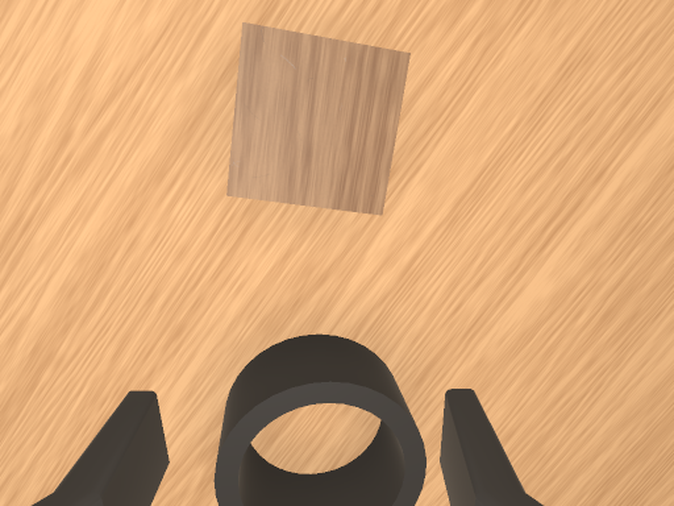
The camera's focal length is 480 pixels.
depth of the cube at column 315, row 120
168 mm

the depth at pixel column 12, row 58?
202 mm

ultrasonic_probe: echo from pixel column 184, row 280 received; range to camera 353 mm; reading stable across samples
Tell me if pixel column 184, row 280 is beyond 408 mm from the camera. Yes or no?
no

